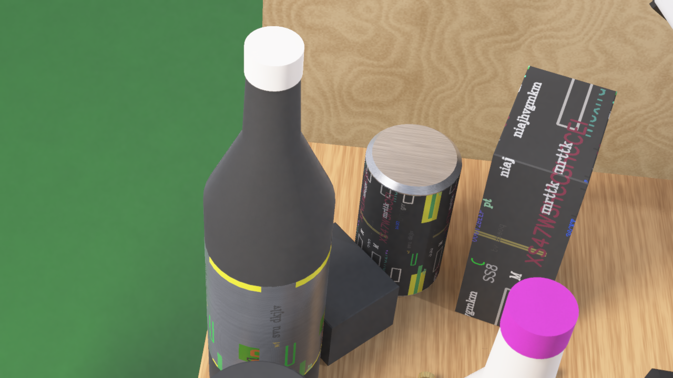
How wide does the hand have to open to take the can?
6.4 centimetres
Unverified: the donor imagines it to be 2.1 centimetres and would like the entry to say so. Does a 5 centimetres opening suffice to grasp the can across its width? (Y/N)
N
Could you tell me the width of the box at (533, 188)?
6.1 centimetres
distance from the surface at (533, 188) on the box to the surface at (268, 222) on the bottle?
18.9 centimetres
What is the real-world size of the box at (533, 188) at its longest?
19.1 centimetres
